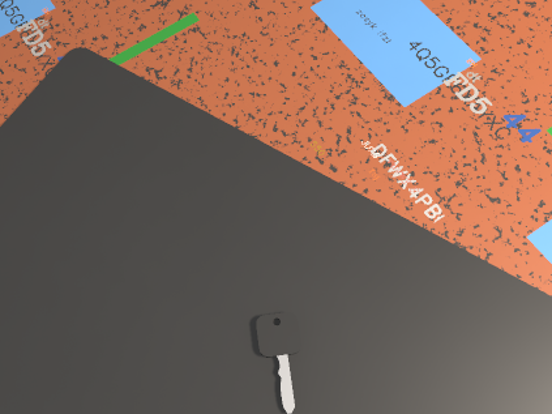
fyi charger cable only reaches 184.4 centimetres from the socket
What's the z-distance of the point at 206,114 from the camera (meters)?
0.337
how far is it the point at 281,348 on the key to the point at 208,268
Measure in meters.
0.06
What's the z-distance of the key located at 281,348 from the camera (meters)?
0.272
